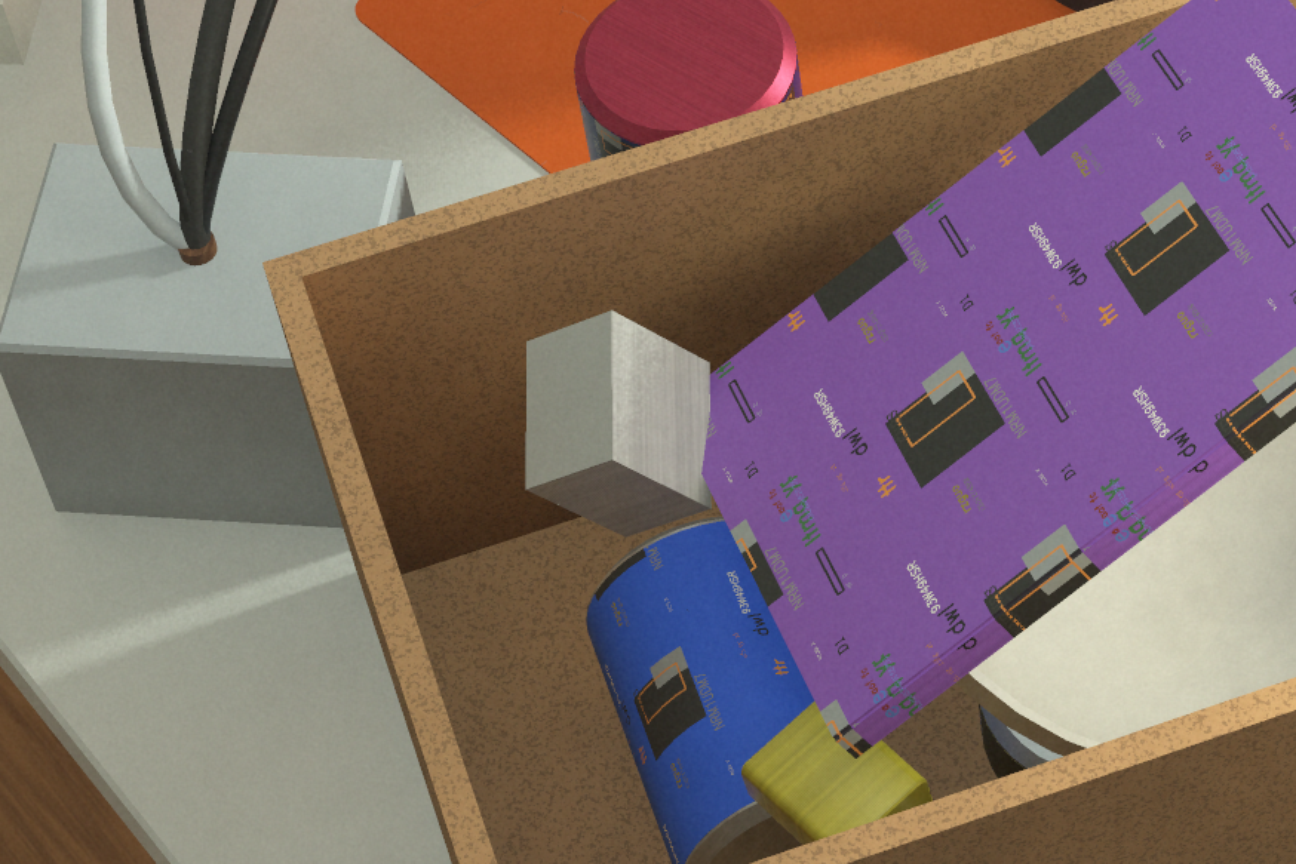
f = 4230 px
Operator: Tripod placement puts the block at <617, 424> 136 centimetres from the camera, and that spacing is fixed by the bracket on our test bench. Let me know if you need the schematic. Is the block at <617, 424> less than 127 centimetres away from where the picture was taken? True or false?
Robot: false
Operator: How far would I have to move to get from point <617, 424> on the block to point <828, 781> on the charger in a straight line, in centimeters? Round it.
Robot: Straight line: 13 centimetres.
